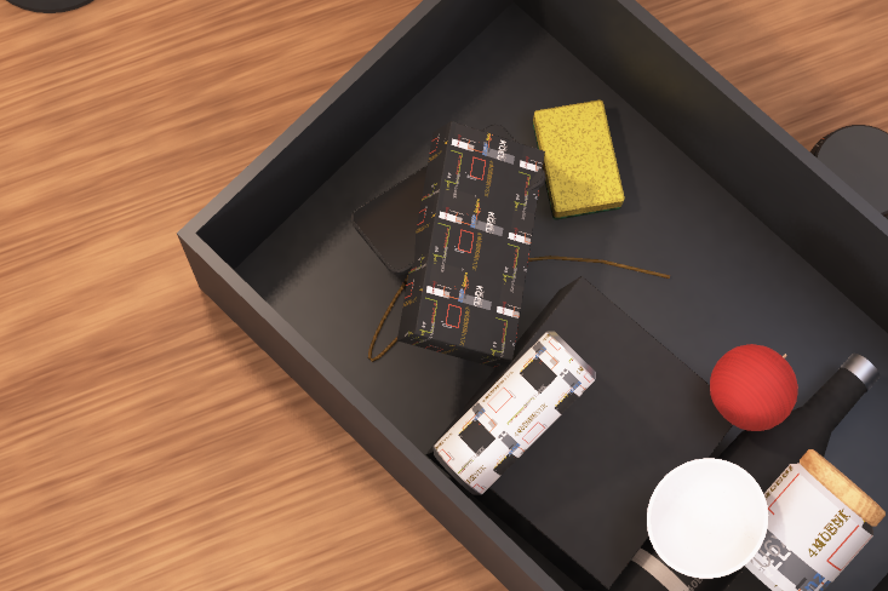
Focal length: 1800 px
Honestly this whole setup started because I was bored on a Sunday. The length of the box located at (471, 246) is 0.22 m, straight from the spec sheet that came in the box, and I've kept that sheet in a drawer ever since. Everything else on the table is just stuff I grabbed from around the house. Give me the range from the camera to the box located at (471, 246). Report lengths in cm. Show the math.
Actual size = 22.0 cm (as stated)
Edges: (454, 354), (492, 135)
Size in the image = sqrt((492 - 454)^2 + (354 - 135)^2) = 222 px
Depth = focal length * actual size / size in the image = 1800 * 22.0 / 222 = 178.4 cm
